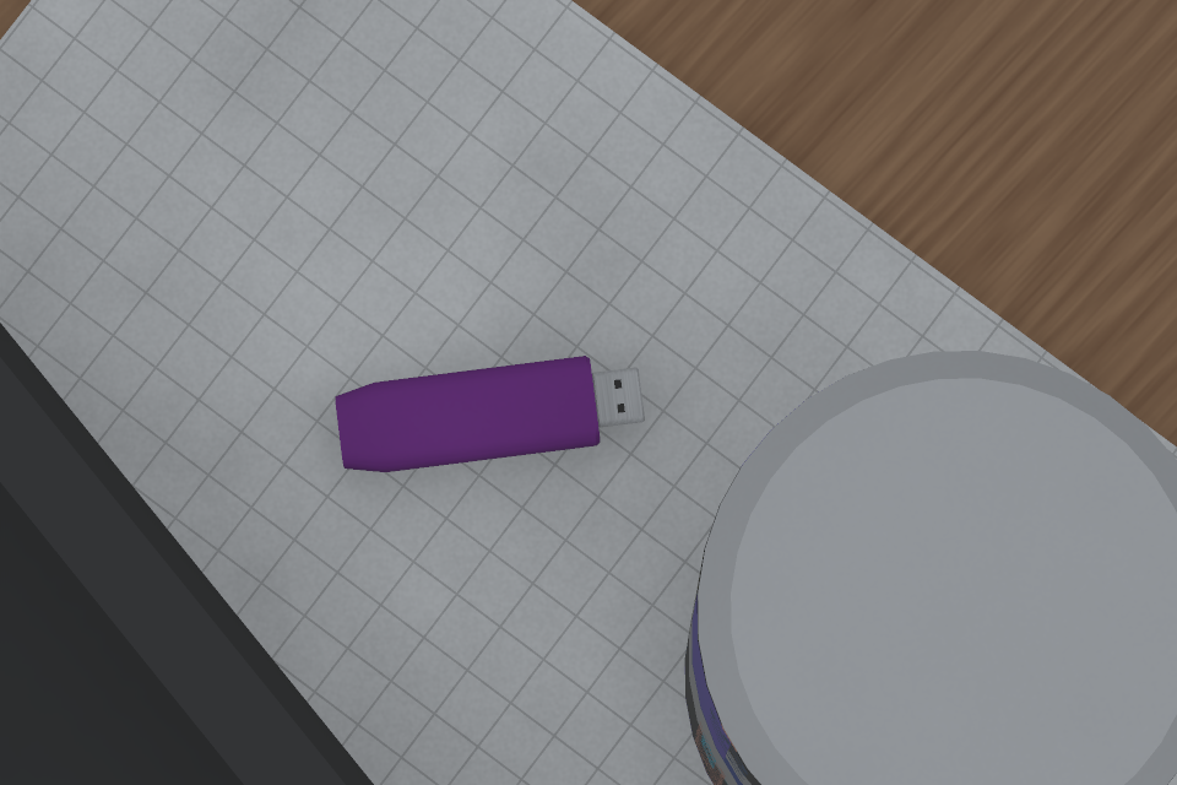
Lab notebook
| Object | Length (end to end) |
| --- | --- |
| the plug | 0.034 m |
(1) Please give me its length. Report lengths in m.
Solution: 0.034 m.
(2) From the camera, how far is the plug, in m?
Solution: 0.534 m.
